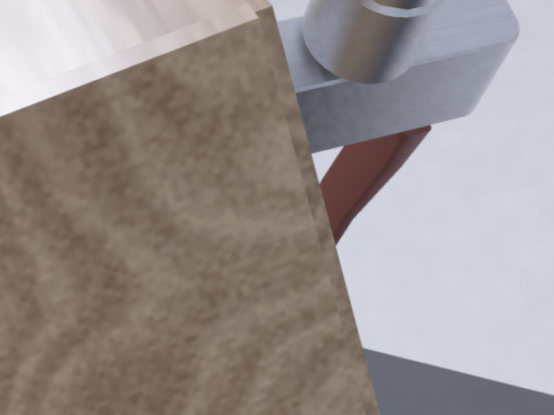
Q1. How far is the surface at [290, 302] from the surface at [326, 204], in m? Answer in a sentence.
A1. Taking depth into account, the surface at [290, 302] and the surface at [326, 204] are 0.402 m apart.

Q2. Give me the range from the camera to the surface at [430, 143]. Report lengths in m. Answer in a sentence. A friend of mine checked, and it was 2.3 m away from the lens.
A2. Measured from the camera, the surface at [430, 143] is 2.3 m away.

